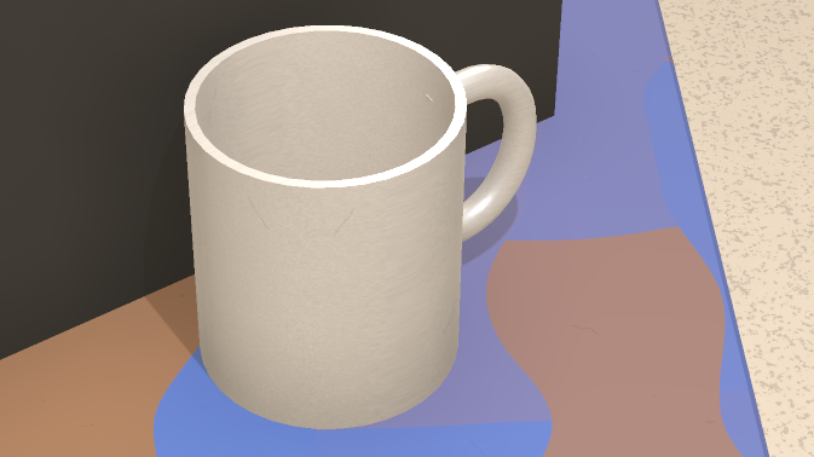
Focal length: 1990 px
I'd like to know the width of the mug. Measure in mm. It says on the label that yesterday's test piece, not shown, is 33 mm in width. 79 mm.
